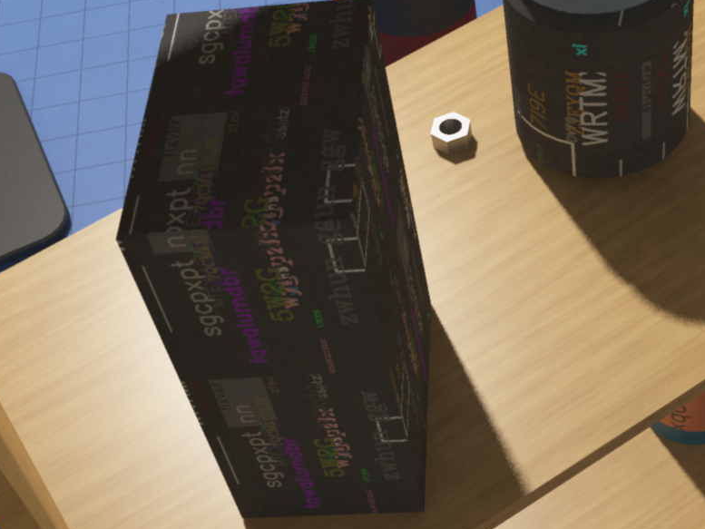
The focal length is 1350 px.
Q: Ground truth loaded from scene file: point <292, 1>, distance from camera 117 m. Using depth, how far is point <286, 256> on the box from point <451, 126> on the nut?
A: 24 cm
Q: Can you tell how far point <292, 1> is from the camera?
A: 117 m can't be right. It looks like about 117 cm.
